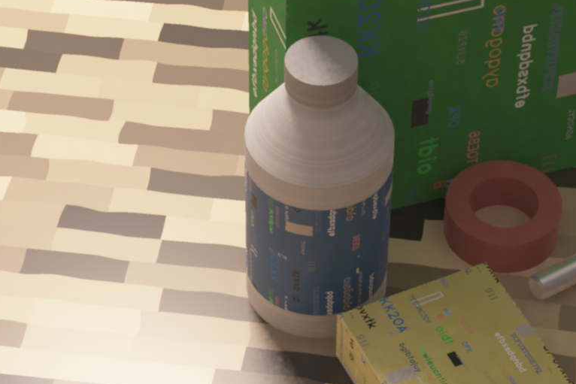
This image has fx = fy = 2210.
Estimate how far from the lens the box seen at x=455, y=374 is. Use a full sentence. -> The camera is separated from the box seen at x=455, y=374 by 92.8 cm.
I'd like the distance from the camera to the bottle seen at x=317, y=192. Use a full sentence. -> The distance between the lens and the bottle seen at x=317, y=192 is 91.2 cm.
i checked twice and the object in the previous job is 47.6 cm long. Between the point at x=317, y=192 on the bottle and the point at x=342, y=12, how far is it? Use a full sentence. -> The segment joining the point at x=317, y=192 on the bottle and the point at x=342, y=12 has a length of 8 cm.
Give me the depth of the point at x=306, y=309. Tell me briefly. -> The depth of the point at x=306, y=309 is 96.6 cm.
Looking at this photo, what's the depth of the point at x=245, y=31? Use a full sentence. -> The z-distance from the camera to the point at x=245, y=31 is 111.8 cm.
